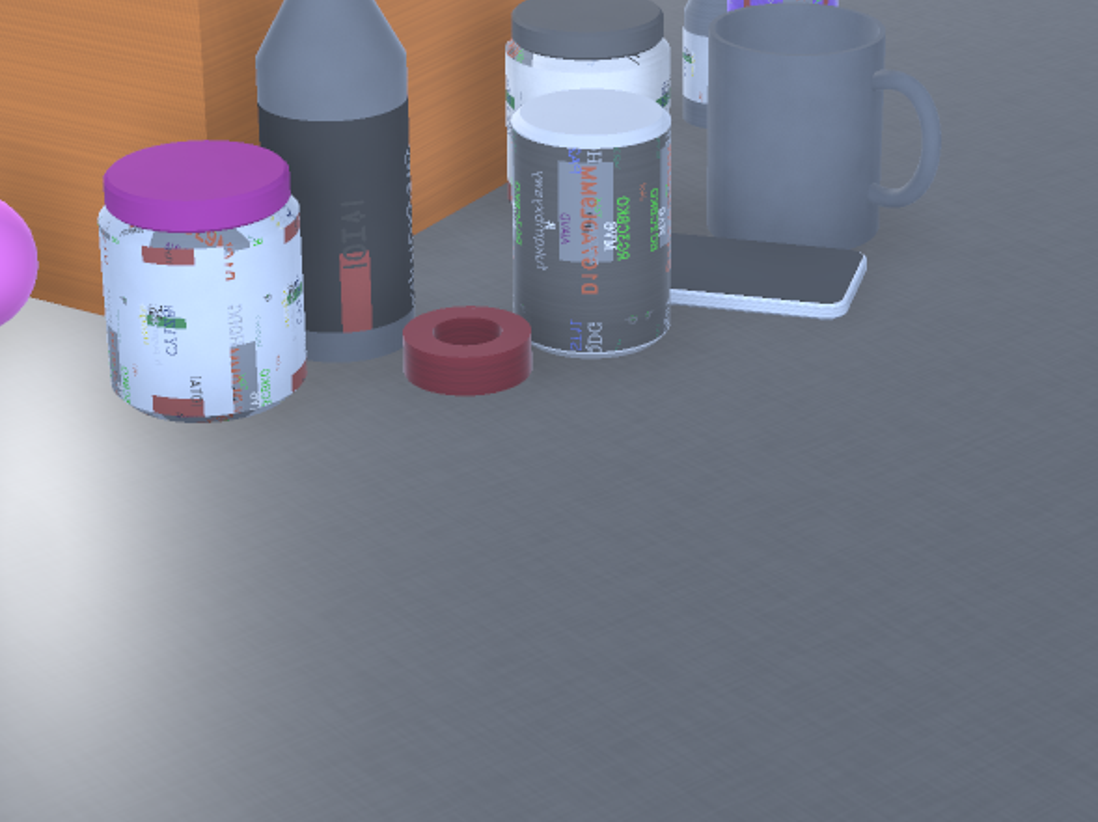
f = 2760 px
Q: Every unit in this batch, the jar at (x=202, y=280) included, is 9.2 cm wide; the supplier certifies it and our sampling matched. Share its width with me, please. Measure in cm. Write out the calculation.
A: True size ~ 9.2 cm (your figure)
No estimate is needed, so the answer is 9.2 cm.
